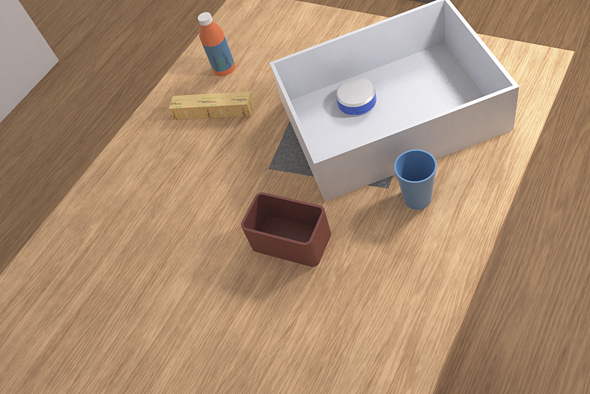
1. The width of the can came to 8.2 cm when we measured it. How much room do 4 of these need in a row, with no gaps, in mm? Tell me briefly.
That would be 328 millimeters.
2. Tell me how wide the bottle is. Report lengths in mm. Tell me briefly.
54 millimeters
